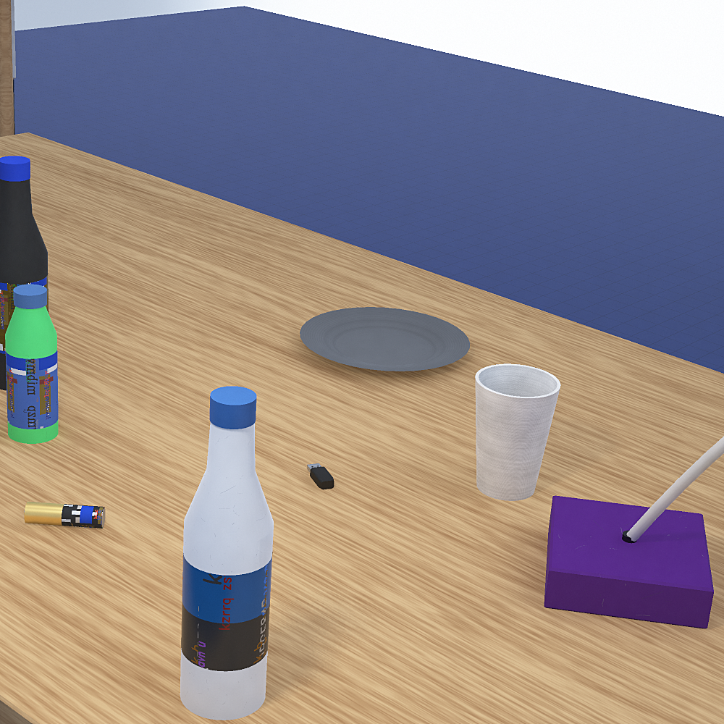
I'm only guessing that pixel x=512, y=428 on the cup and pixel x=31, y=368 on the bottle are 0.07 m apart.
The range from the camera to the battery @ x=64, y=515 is 1.24 m.
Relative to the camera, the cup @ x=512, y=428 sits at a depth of 1.31 m.
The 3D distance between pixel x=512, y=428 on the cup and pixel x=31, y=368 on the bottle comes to 0.44 m.
